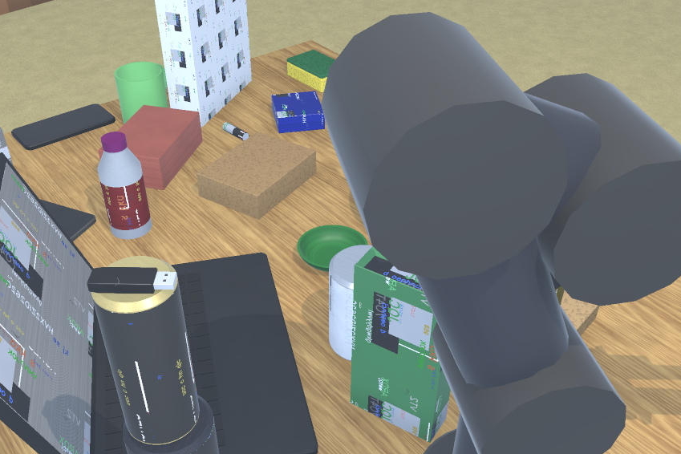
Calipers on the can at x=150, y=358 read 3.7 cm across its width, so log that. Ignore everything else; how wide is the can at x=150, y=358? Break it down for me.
True size ≈ 3.7 cm (as stated)
So the width is 3.7 cm.
